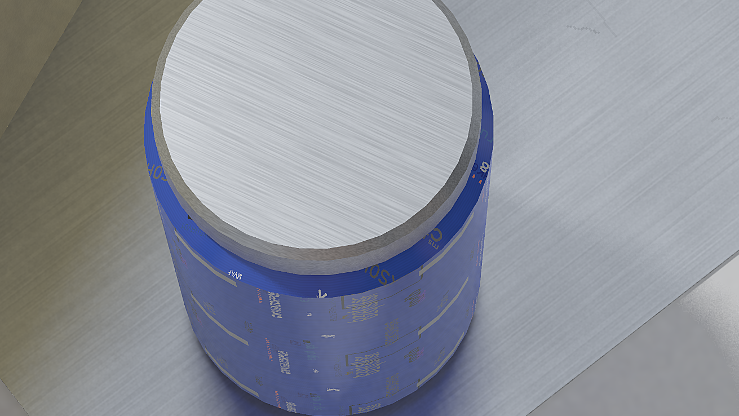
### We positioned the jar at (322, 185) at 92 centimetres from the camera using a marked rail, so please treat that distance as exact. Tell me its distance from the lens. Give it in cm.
Depth: 92cm.

